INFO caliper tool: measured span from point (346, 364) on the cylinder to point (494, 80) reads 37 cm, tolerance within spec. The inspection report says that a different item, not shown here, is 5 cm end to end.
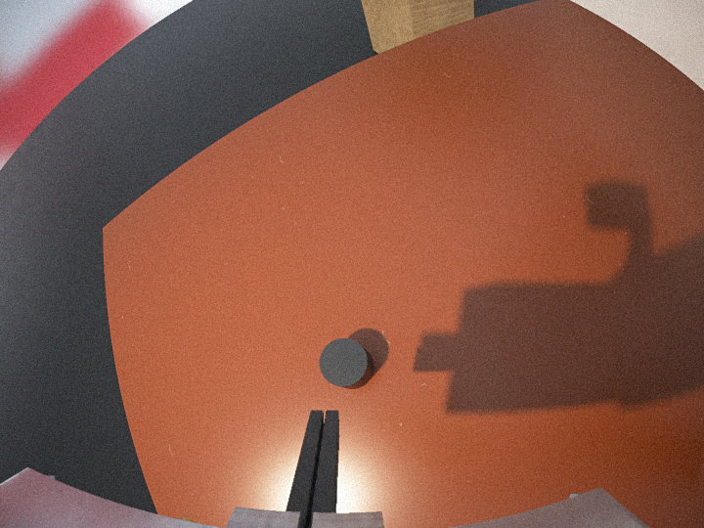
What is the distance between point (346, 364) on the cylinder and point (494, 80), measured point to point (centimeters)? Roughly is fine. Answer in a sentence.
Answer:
As the crow flies, point (346, 364) on the cylinder to point (494, 80) is 37 cm.
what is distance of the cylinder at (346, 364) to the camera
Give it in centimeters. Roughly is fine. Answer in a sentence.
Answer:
The range from the camera to the cylinder at (346, 364) is 24 cm.
